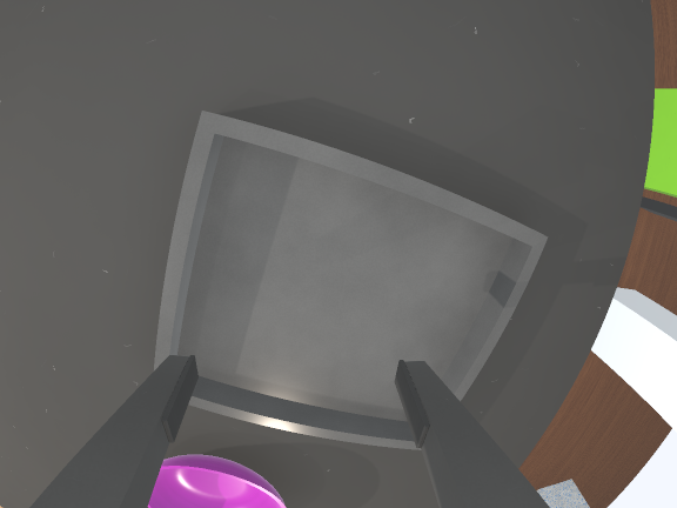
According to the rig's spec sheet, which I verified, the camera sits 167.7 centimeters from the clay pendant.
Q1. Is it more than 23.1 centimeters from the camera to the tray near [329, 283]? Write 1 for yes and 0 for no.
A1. 0

